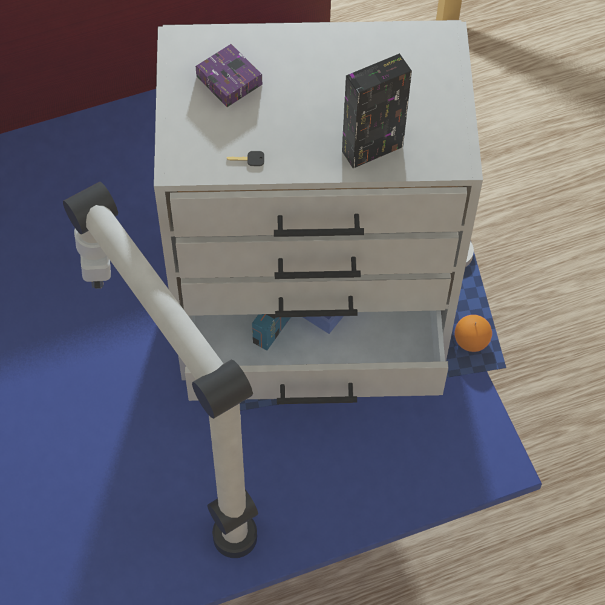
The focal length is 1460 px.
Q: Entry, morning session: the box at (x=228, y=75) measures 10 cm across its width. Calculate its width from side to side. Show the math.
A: Actual size = 10.0 cm, as given
No estimate is needed, so the answer is 10.0 cm.
